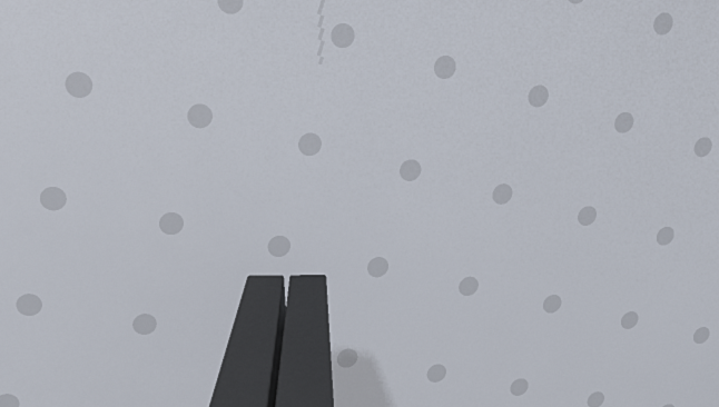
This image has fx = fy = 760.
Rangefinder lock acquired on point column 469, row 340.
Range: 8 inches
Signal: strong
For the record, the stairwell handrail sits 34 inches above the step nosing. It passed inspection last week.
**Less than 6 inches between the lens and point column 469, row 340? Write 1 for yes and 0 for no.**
0

